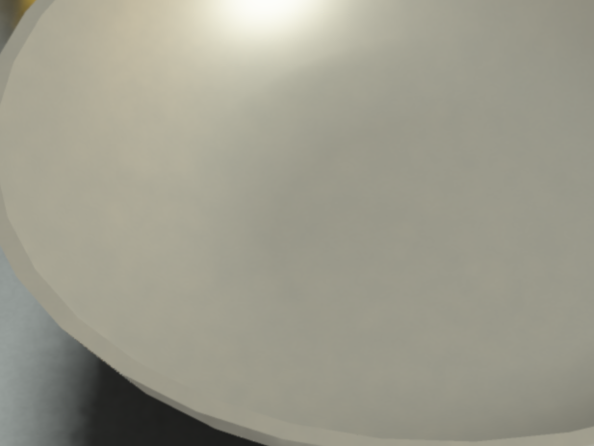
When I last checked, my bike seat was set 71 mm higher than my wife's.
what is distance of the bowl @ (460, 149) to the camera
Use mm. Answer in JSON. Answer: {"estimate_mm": 398}
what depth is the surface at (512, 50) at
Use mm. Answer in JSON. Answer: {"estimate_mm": 412}
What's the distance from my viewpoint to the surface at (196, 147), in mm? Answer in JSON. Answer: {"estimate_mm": 396}
